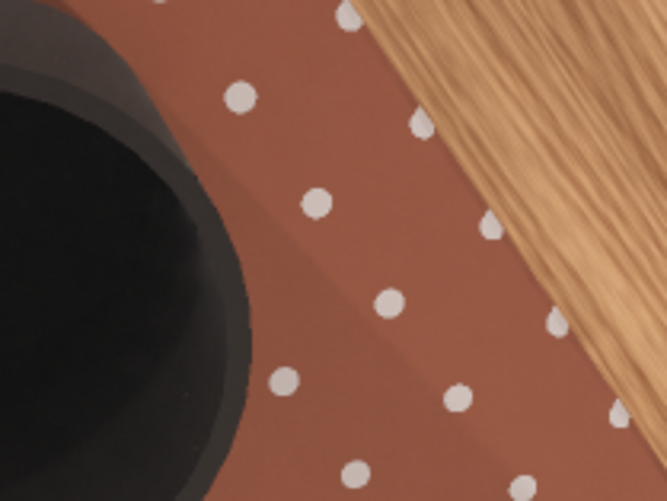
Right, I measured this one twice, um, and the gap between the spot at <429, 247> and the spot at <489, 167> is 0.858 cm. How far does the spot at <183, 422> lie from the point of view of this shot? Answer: Approx. 0.158 meters.
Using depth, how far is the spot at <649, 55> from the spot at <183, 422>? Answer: Approx. 1.007 meters.
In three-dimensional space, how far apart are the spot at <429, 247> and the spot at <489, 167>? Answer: That 0.858 cm doesn't fit this picture. I'd estimate 0.858 meters.
